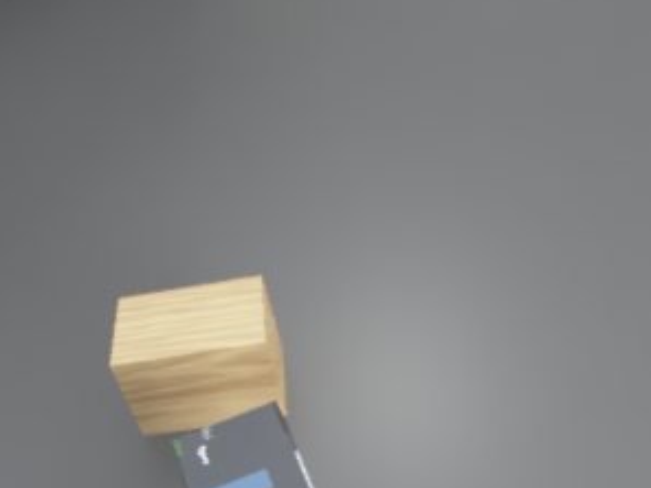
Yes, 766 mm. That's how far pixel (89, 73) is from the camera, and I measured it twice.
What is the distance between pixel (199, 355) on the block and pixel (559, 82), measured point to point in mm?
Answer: 365 millimeters
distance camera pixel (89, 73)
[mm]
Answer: No need to estimate: it's 766 millimeters.
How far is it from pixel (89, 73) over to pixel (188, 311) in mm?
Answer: I get 399 millimeters.
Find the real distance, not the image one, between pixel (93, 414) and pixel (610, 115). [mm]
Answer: I get 396 millimeters.
